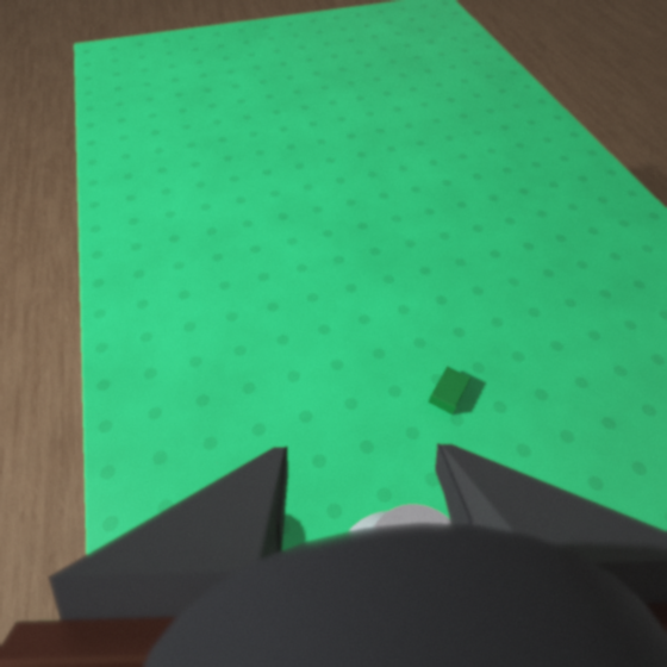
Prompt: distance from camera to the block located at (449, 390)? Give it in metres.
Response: 0.323 meters.

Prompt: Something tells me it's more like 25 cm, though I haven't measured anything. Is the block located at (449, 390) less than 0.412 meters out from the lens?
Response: Yes.

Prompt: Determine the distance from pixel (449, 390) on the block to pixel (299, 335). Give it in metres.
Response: 0.116 meters.

